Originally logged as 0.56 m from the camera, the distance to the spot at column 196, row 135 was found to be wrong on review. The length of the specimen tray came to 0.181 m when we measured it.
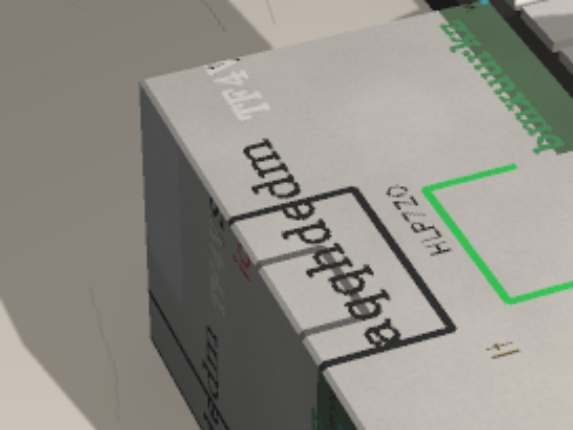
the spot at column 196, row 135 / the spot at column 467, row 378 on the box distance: 0.081 m
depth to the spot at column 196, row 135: 0.43 m
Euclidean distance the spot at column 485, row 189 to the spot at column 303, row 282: 0.042 m
